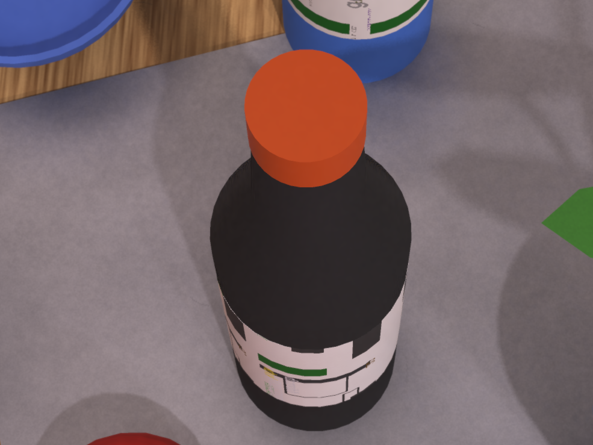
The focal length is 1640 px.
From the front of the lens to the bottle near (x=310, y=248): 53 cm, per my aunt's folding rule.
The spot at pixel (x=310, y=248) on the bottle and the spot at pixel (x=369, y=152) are 23.8 cm apart.
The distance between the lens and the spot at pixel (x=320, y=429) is 71.5 cm.
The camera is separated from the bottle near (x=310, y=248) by 53 cm.
